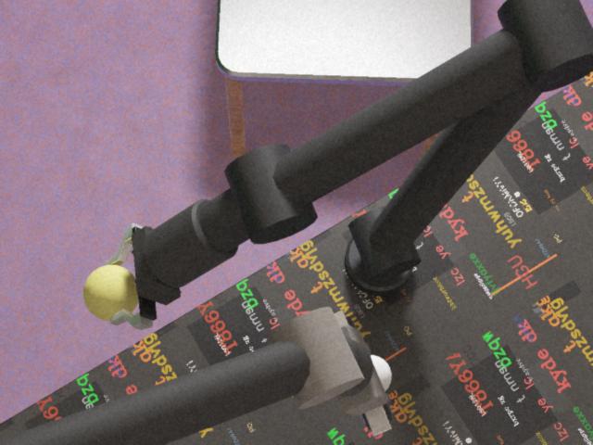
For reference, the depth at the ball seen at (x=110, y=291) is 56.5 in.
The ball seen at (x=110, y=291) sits 56.5 in from the camera.
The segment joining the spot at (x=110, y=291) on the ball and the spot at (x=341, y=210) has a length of 58.9 in.
